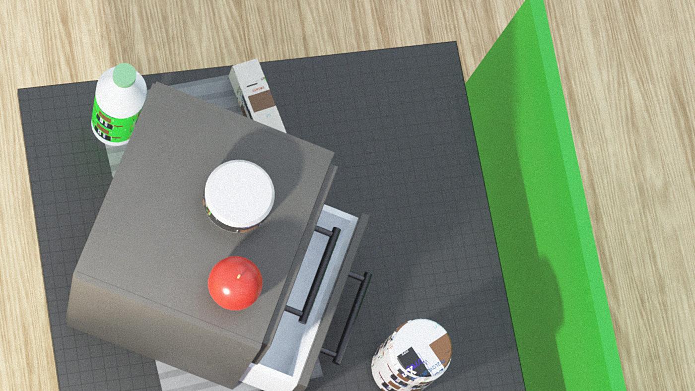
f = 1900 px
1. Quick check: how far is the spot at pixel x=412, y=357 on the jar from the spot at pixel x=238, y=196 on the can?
0.34 m
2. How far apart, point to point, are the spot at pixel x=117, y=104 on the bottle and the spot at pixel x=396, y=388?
0.53 m
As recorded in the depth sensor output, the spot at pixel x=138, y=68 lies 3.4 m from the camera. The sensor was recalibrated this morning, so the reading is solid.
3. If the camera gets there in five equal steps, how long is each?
0.68 m
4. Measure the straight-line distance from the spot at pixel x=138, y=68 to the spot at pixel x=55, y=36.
0.16 m
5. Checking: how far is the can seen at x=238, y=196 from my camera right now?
2.38 m
